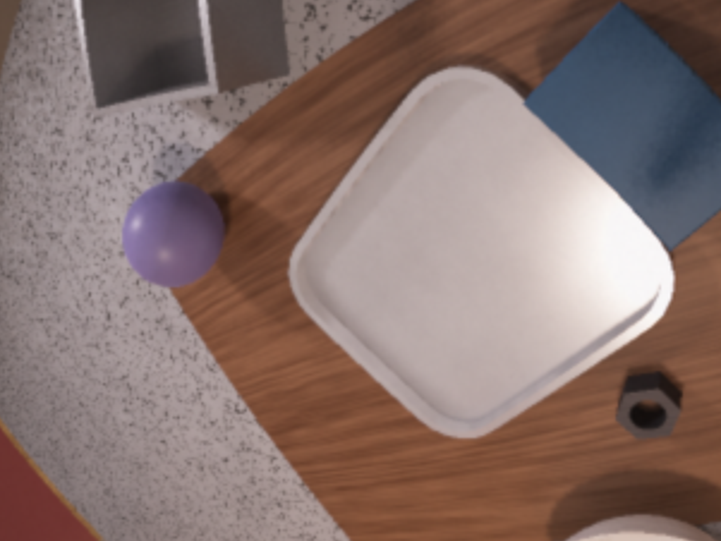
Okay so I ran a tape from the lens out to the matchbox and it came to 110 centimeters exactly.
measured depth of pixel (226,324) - 41.2 centimeters.
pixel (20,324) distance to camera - 63.2 centimeters.
